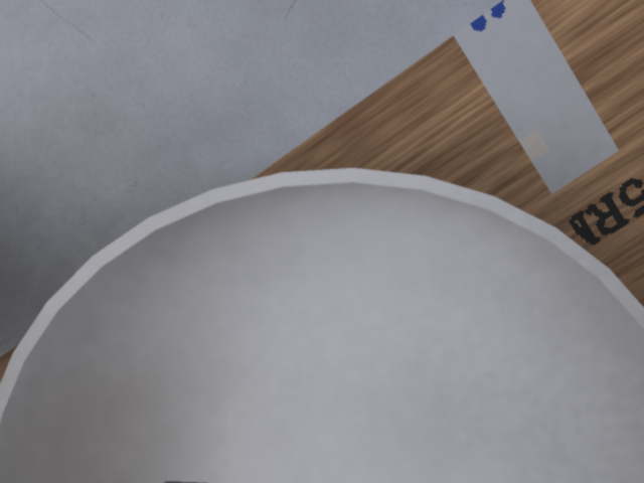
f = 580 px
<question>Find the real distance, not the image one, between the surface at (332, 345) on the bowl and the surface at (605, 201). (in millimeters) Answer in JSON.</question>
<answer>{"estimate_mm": 89}</answer>
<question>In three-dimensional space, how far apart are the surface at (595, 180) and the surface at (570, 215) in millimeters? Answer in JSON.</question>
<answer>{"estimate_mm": 12}</answer>
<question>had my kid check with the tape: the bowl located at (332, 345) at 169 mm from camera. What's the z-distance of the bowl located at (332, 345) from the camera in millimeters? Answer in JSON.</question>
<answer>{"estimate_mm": 169}</answer>
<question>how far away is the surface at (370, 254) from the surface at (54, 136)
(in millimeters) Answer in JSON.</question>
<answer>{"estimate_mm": 94}</answer>
